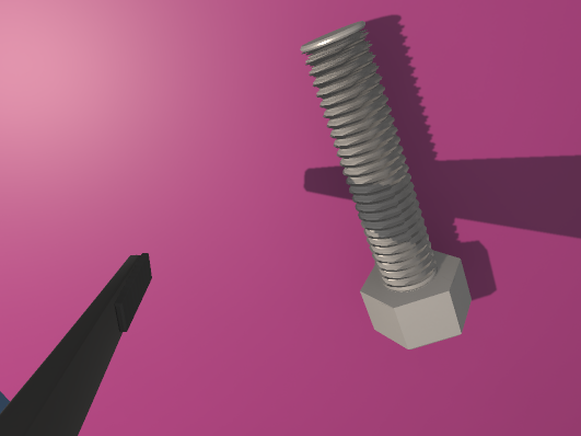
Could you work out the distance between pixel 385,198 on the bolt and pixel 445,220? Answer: 0.041m
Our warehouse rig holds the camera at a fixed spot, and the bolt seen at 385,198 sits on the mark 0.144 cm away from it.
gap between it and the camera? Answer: That 0.144 cm doesn't fit this picture. I'd estimate 0.144m.
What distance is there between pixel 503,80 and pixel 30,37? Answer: 0.152m
